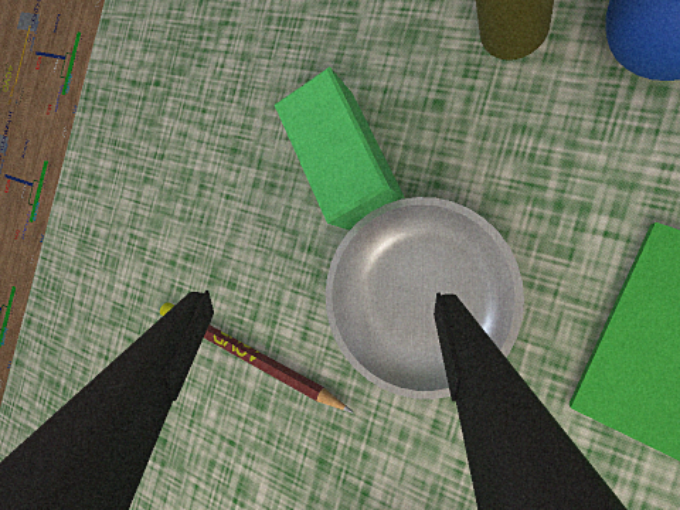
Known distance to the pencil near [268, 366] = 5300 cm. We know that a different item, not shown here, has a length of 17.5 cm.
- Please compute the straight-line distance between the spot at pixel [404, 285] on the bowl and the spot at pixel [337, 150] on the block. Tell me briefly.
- Around 6 cm, point to point.
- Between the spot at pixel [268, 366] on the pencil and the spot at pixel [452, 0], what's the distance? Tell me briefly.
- It's about 17.7 cm.
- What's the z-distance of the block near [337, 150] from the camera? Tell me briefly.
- Around 15.8 cm.
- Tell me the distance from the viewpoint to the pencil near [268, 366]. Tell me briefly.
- 5300 cm can't be right. It looks like about 18.9 cm.
